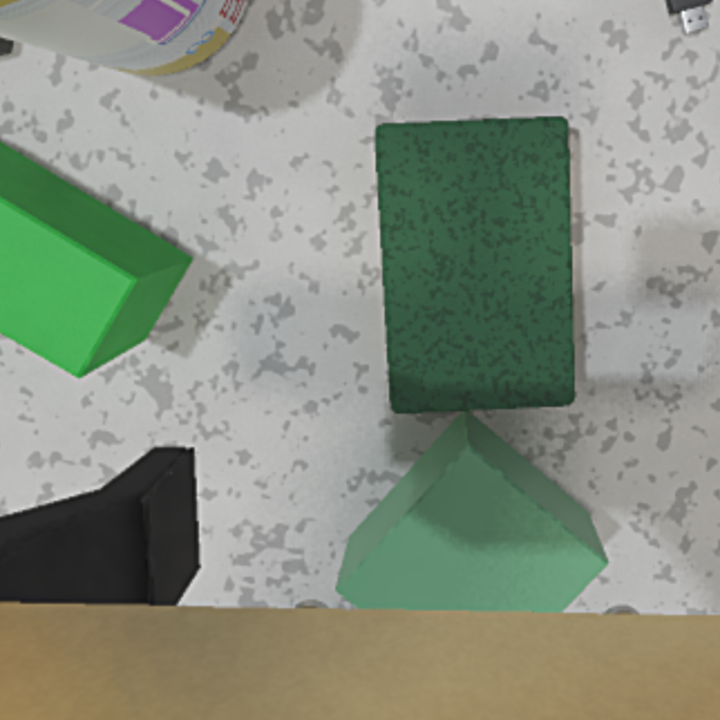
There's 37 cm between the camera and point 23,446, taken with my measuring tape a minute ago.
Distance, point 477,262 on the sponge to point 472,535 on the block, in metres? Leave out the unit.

0.102

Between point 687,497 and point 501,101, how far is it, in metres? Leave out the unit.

0.187

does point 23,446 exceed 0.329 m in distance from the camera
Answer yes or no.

Yes.

